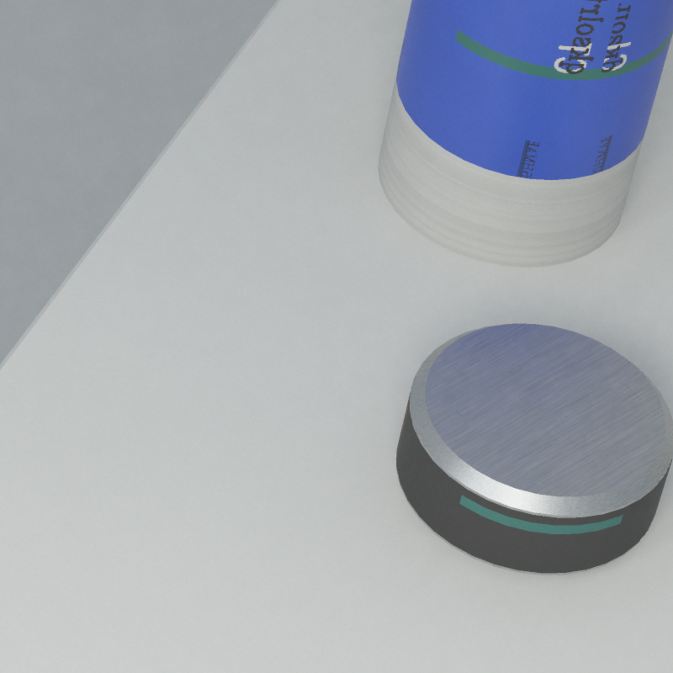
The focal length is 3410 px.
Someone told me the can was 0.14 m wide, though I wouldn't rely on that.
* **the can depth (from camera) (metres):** 1.052
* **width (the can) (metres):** 0.083
